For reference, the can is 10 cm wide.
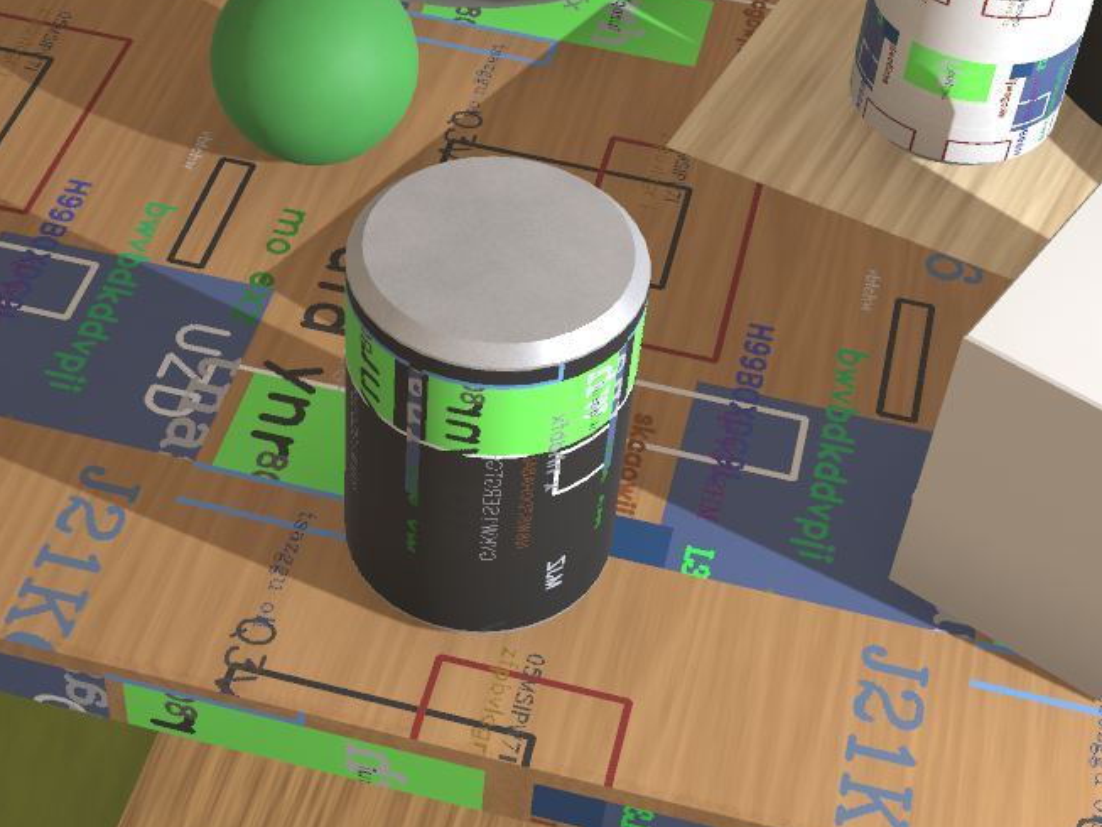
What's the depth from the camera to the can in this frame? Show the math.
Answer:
Physical span: about 10.0 cm, as given
Opposite edges: (345, 395), (632, 395)
Span in the image = 632 - 345 = 287 px
Focal length: about 2100 px
Depth = focal length * physical span / span in the image = 2100 * 10.0 / 287 = 73.2 cm
